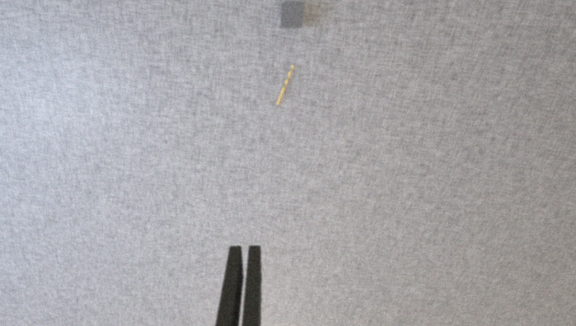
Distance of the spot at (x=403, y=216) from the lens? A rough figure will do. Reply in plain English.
The spot at (x=403, y=216) sits 45 cm from the camera.

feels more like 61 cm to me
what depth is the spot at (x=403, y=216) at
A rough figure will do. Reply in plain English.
Along the camera's viewing axis, the spot at (x=403, y=216) is 45 cm out.

